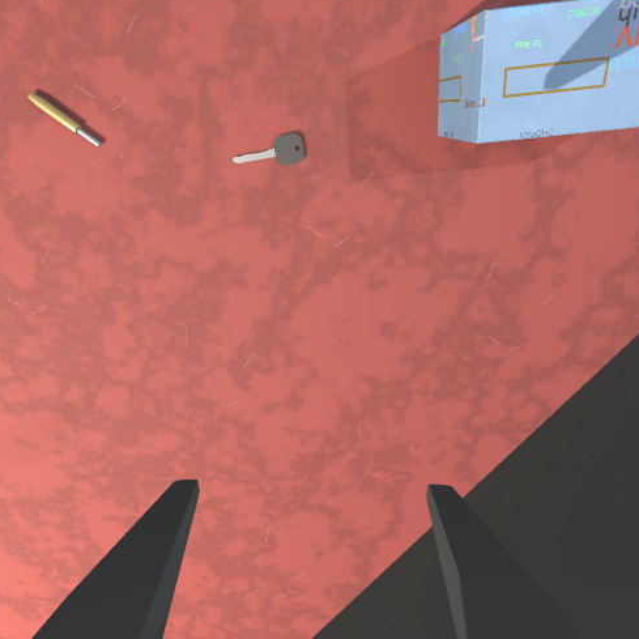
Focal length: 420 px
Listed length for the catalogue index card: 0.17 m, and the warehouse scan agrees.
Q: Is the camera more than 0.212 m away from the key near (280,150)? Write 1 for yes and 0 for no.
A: 1
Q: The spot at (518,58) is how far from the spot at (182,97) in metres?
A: 0.227
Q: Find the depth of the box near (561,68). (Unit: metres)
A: 0.23
